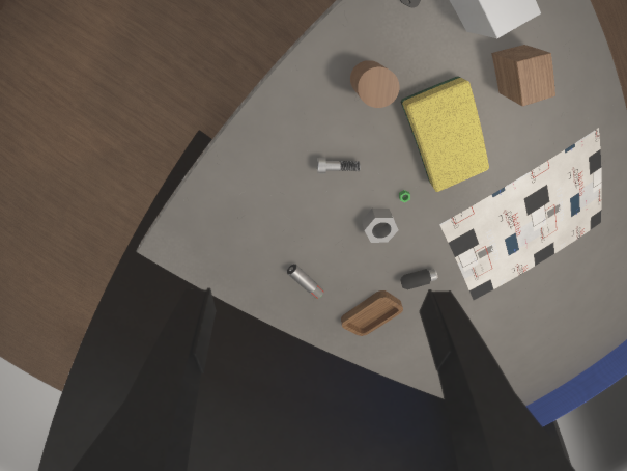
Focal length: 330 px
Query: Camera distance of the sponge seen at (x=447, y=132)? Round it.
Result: 32 centimeters.
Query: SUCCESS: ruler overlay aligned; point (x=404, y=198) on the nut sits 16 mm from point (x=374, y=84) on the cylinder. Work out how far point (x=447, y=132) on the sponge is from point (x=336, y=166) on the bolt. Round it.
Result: 13 centimeters.
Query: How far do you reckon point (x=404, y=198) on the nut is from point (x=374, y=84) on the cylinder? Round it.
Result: 16 mm can't be right. It looks like about 16 centimeters.
